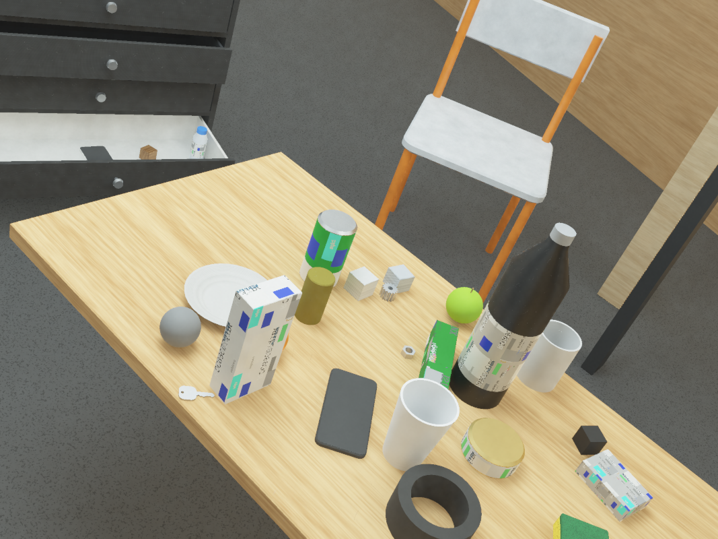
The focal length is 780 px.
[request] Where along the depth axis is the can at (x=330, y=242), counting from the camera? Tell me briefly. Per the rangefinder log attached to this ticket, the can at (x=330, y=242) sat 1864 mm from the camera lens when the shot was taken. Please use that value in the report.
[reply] The camera is 1864 mm from the can at (x=330, y=242).
